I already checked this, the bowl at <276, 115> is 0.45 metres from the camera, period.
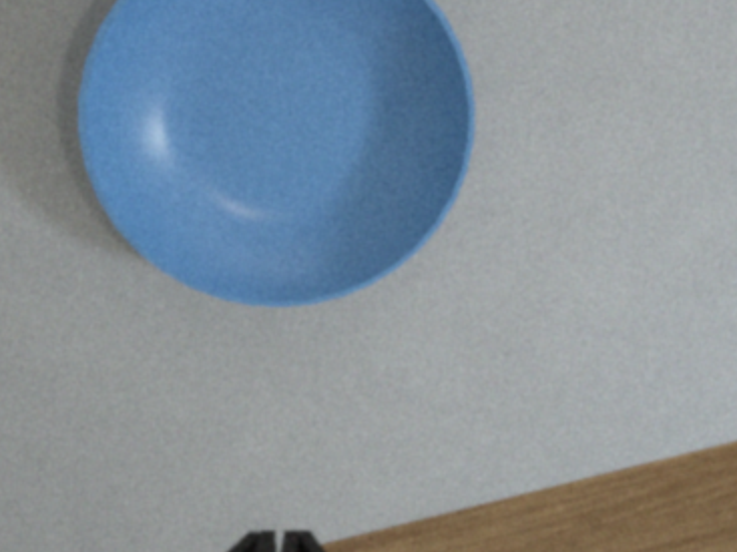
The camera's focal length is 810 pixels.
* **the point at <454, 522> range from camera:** 1.695 metres.
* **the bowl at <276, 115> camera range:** 0.45 metres.
